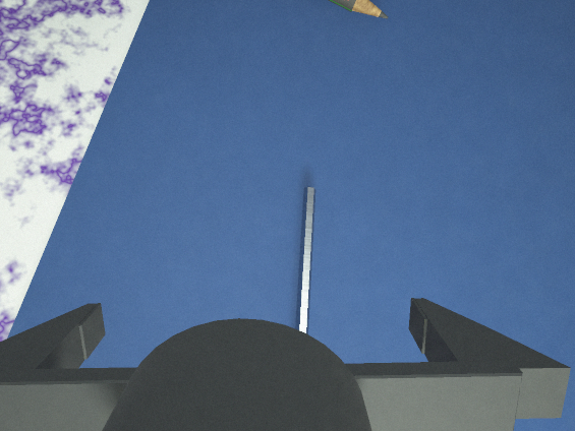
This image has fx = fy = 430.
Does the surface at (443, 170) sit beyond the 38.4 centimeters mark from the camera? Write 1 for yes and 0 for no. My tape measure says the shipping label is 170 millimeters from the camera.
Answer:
0
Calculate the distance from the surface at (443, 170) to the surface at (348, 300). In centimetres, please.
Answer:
about 10 centimeters
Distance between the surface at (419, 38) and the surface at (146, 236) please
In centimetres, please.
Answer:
about 21.6 centimeters
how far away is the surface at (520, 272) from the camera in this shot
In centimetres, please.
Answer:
about 24.8 centimeters
